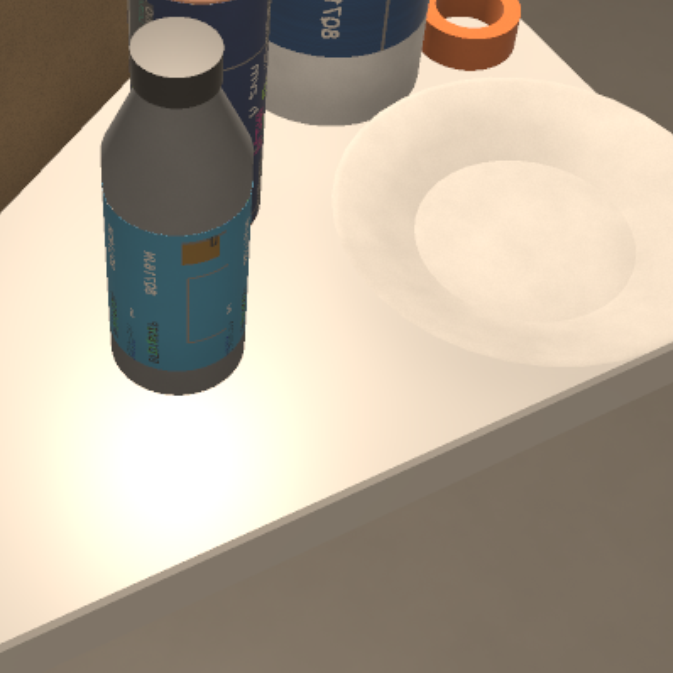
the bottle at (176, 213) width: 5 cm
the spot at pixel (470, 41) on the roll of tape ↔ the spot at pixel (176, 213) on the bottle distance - 24 cm.
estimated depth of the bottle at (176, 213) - 50 cm.
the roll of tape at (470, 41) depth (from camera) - 69 cm.
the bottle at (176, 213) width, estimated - 5 cm.
